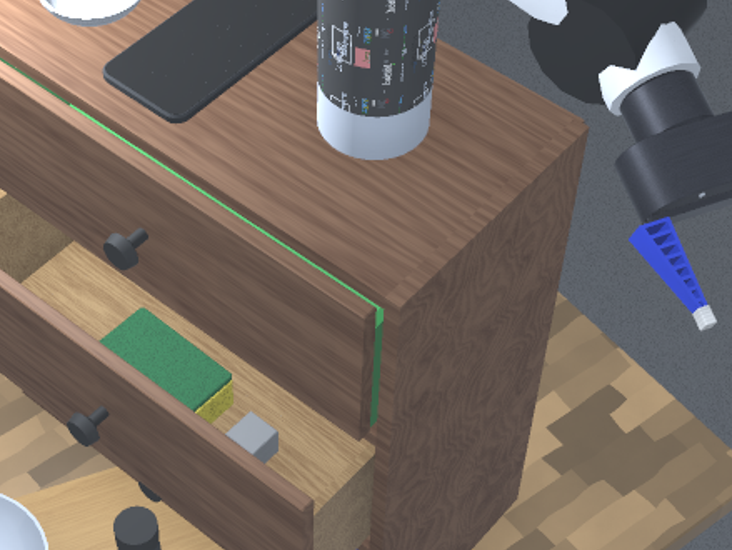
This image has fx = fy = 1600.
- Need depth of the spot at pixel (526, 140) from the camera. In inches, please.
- 42.3 inches.
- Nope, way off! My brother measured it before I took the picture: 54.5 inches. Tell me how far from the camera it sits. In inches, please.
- 54.5 inches.
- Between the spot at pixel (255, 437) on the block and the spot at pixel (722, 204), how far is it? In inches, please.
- 20.5 inches.
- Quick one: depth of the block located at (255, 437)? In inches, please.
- 63.2 inches.
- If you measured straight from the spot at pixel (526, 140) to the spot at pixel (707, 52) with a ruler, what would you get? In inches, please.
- 89.2 inches.
